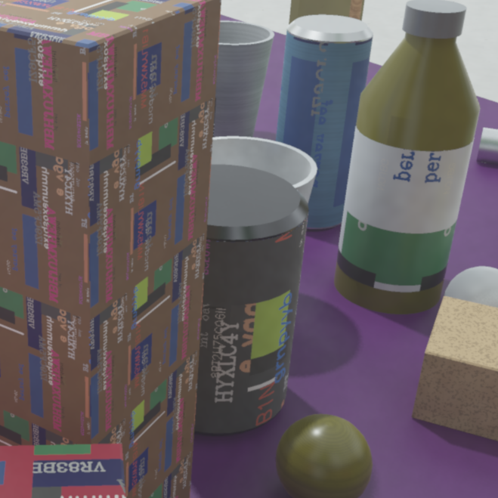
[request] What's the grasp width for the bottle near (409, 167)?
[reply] Just about 0.061 metres.
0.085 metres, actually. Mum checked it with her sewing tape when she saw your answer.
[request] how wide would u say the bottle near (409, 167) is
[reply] According to the information above, 0.085 metres.
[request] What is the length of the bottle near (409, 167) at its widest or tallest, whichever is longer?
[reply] It's 0.241 metres long.
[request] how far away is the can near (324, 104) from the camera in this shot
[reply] The camera is 0.797 metres from the can near (324, 104).
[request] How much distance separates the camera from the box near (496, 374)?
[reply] 0.579 metres.
